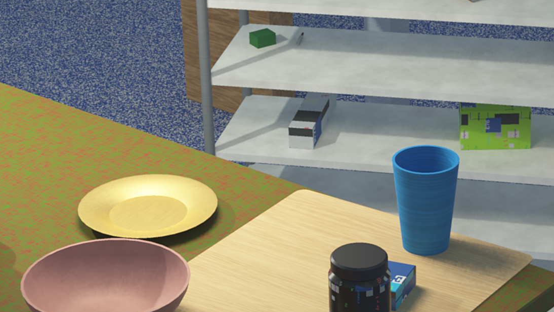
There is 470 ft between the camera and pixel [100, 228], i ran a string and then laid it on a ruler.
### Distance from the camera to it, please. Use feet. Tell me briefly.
I think there's been a mix-up: it looks like 6.9 ft, not 470 ft.

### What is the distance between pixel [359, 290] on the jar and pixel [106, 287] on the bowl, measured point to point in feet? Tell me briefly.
My estimate is 1.1 ft.

